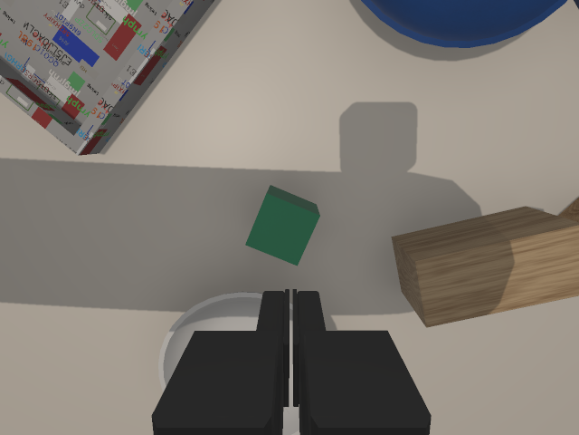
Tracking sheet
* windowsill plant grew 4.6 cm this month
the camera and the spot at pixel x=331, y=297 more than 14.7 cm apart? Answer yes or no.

Yes

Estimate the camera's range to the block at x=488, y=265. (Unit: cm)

17.1 cm

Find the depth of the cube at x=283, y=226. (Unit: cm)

18.2 cm

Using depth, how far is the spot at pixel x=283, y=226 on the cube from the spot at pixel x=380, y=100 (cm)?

9.1 cm

